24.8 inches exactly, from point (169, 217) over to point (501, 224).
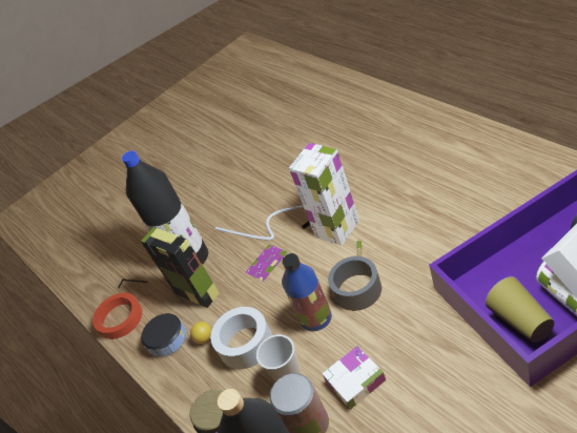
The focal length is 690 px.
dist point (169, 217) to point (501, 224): 24.8 inches
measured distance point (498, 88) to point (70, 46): 90.7 inches
